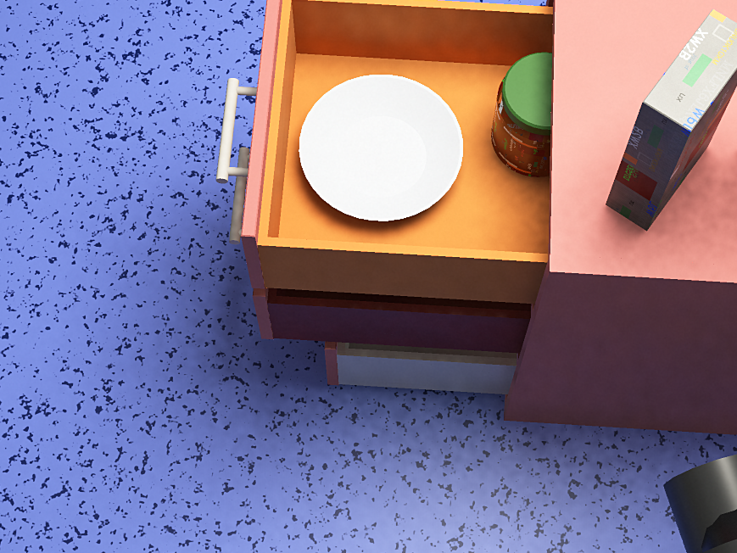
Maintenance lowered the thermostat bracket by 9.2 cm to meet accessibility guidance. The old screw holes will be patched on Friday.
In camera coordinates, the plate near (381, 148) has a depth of 135.9 cm.
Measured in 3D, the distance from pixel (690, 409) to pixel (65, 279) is 71.1 cm.
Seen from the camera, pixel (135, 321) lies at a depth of 161.4 cm.
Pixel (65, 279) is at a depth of 163.4 cm.
